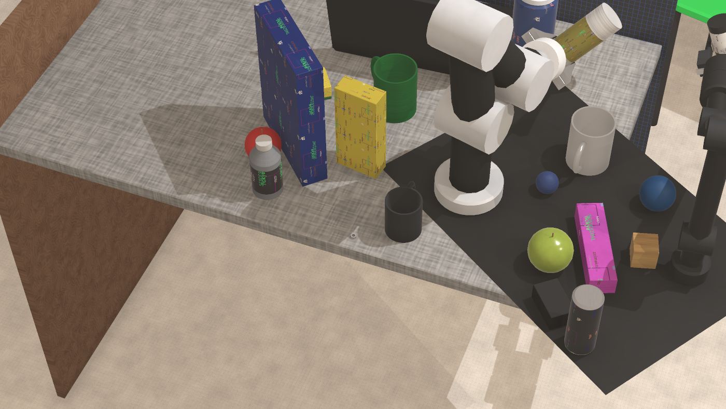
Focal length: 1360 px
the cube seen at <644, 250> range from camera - 7.9 feet
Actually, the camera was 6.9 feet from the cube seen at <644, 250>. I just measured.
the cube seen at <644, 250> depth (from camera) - 6.9 feet
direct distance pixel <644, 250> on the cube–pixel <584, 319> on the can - 0.7 feet
